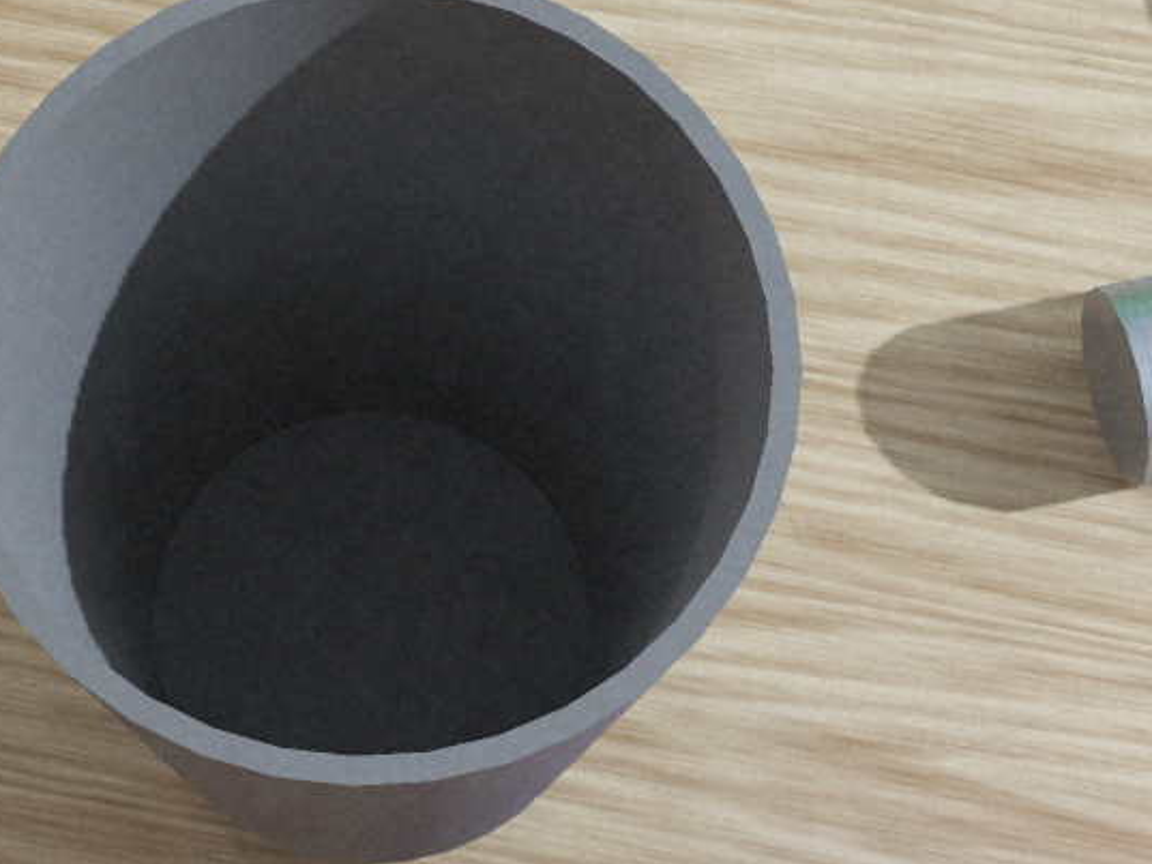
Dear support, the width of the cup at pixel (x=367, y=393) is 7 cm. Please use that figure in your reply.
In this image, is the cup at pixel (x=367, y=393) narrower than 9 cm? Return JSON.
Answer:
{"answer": true}
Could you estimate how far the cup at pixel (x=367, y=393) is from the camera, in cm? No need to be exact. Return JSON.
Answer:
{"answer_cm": 39}
